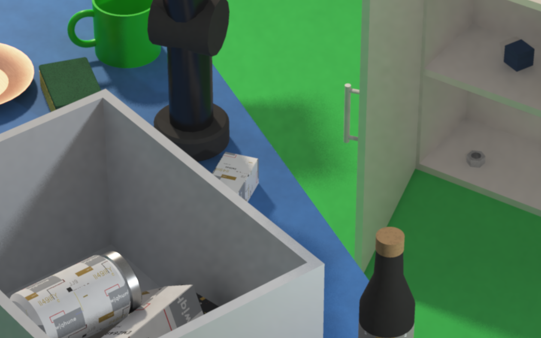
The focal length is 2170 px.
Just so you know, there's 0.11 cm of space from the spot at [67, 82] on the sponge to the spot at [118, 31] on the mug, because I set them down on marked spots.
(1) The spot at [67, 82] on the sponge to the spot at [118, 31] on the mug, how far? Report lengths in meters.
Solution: It looks closer to 0.11 metres, so I'd double-check that 0.11 cm.
